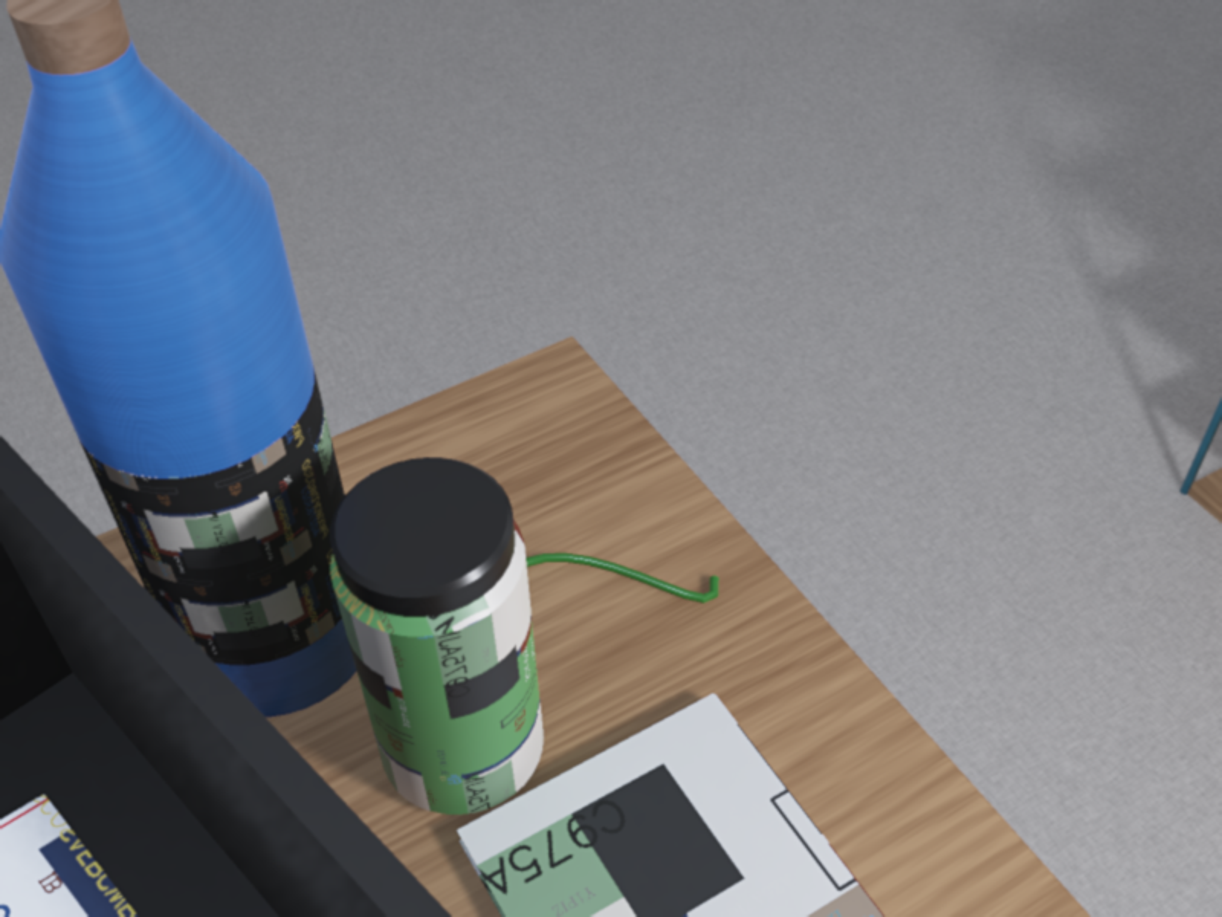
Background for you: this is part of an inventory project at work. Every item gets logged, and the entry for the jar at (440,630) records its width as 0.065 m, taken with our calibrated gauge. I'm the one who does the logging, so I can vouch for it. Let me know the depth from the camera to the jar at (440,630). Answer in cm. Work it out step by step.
True span ≈ 6.5 cm, as given
Edges: (351, 644), (531, 626)
Apparent span = sqrt((531 - 351)^2 + (644 - 626)^2) = 181 px
Focal length ≈ 1340 px
Distance from the camera = focal length * true span / apparent span = 1340 * 6.5 / 181 = 48.1 cm
